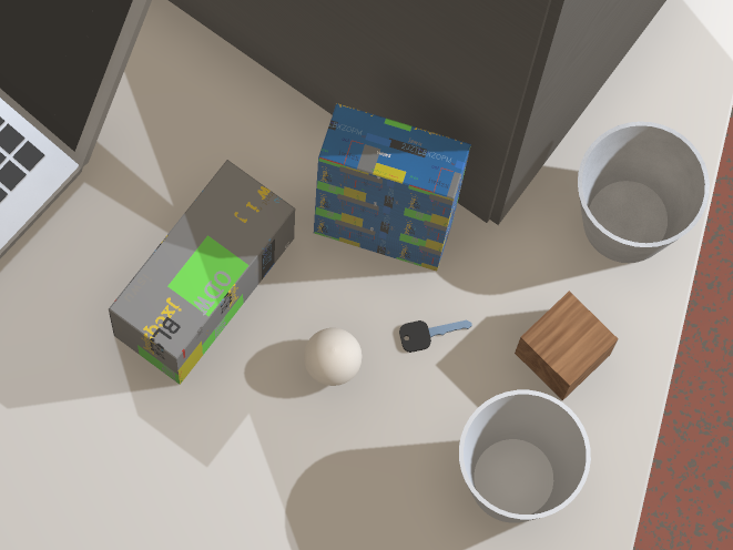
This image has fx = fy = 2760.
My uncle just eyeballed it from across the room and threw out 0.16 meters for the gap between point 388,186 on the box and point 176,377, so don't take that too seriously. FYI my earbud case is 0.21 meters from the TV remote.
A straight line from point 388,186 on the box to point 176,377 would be 0.22 meters long.
